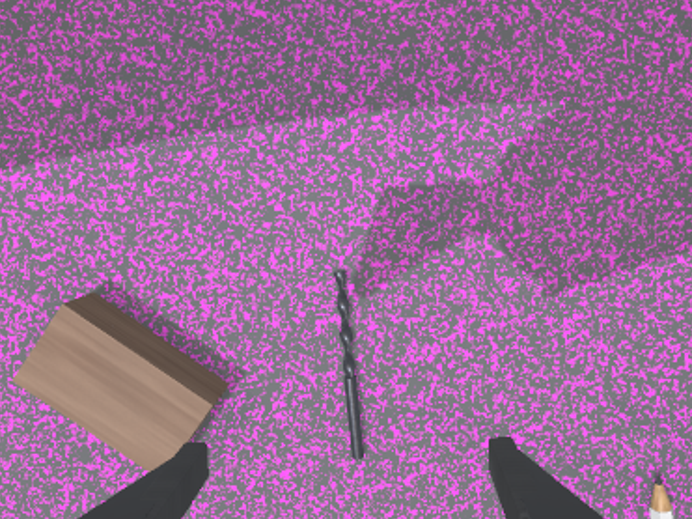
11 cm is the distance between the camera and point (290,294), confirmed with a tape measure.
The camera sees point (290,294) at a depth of 11 cm.
